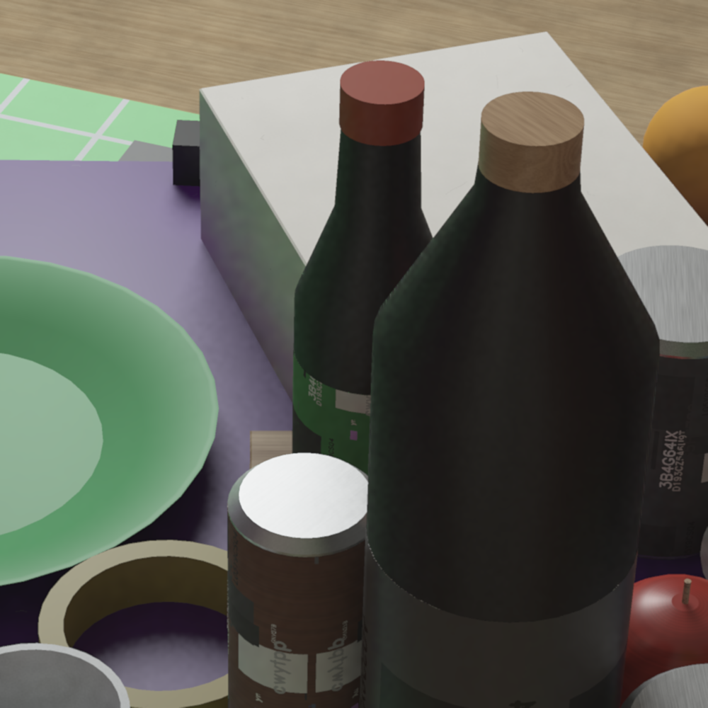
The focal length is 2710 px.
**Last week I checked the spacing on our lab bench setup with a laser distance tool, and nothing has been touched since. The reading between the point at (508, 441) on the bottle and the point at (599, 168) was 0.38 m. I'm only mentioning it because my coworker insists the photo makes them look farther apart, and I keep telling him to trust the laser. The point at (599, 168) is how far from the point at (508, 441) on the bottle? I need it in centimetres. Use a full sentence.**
Going straight from the point at (508, 441) on the bottle to the point at (599, 168) covers 38 cm.

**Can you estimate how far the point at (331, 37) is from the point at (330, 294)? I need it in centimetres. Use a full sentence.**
The straight-line distance between the point at (330, 294) and the point at (331, 37) is 157.2 cm.

